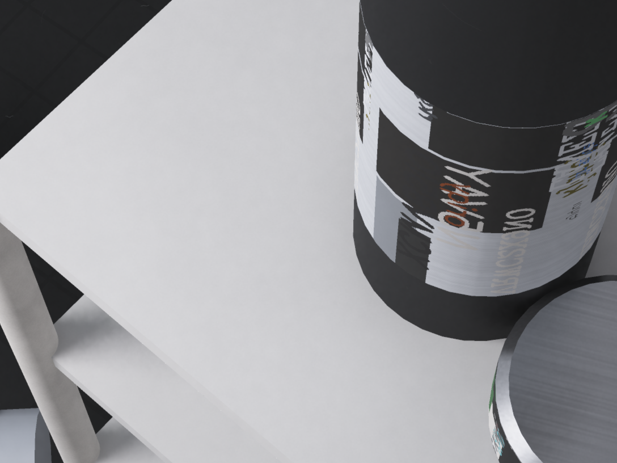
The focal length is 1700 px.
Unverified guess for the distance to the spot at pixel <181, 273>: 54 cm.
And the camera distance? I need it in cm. 61.5
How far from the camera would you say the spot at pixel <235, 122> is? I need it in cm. 64.1
